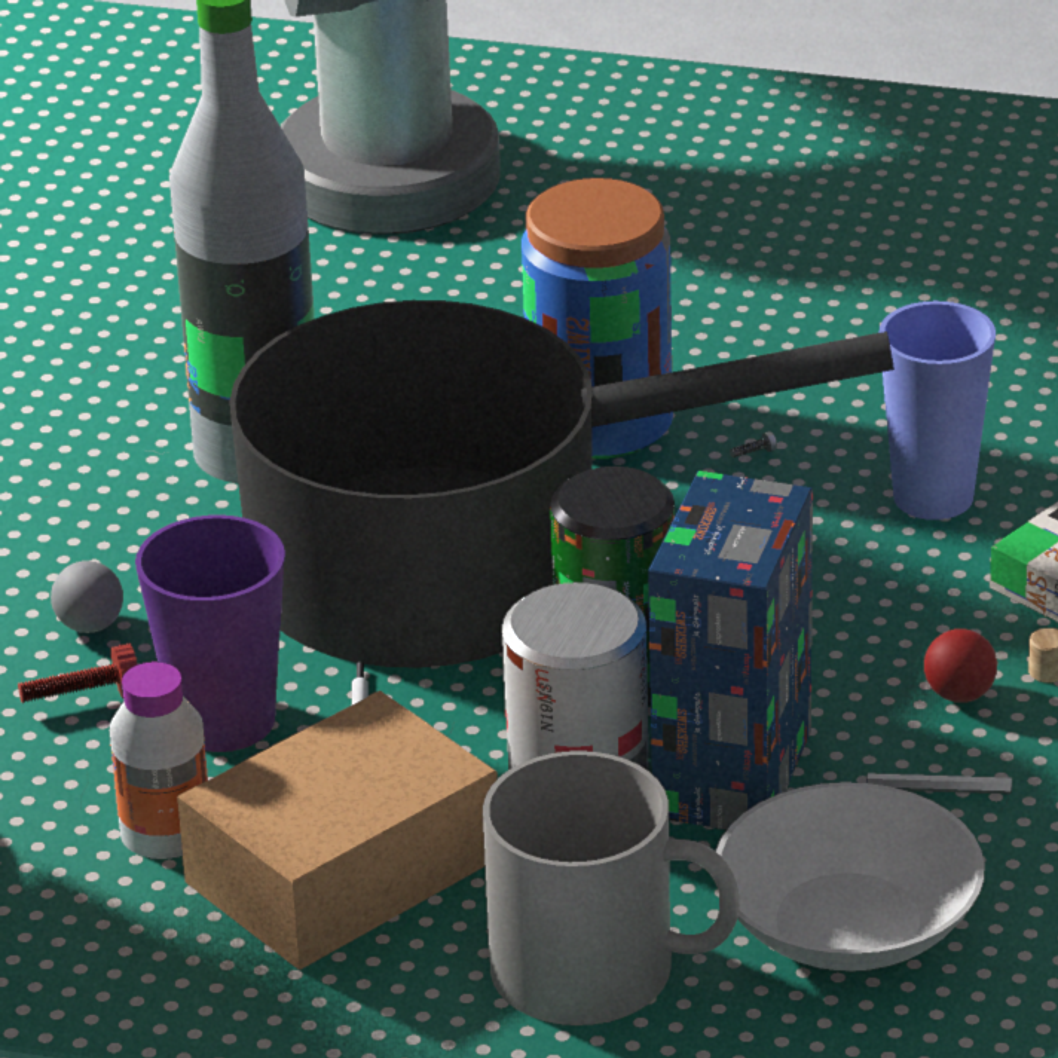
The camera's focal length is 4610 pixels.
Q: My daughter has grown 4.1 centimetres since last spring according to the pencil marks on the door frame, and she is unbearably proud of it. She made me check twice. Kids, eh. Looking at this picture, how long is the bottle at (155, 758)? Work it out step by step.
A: Distance from the camera ≈ 237.9 cm
Edge pixels: (150, 662), (168, 858)
Size in pixels = √((168 - 150)² + (858 - 662)²) = 197 px
True size = distance from the camera × size in pixels / focal length = 237.9 × 197 / 4610 = 10.2 cm
